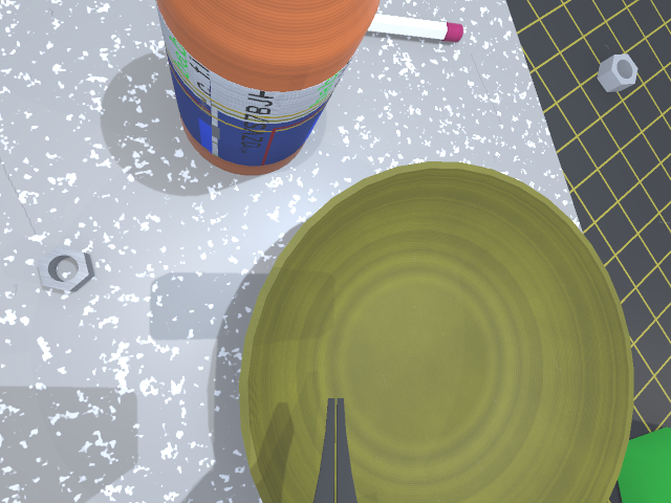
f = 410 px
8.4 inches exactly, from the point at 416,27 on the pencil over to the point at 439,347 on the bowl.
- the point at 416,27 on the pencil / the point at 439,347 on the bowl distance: 8.4 inches
